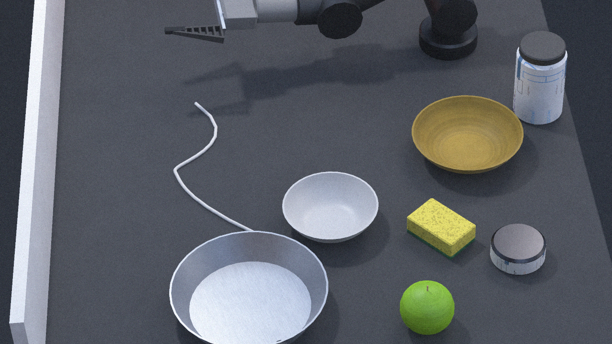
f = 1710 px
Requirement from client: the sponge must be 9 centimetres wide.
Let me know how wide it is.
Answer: 7 centimetres.
